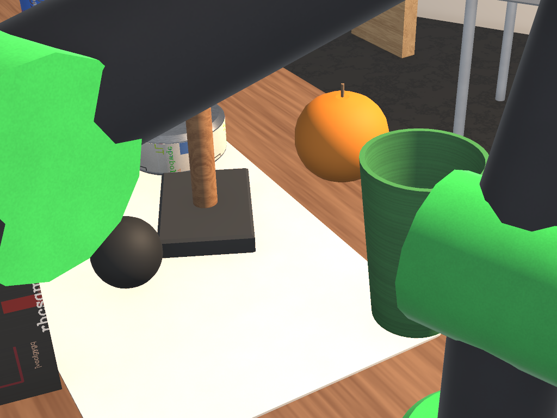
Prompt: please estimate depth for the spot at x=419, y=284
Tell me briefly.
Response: The spot at x=419, y=284 sits about 0.319 meters away.

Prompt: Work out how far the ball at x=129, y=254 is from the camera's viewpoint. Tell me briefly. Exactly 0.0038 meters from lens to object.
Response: I think there's been a mix-up: it looks like 0.51 meters, not 0.0038 meters.

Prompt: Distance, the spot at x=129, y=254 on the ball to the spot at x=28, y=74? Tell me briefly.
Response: About 0.307 meters, straight-line.

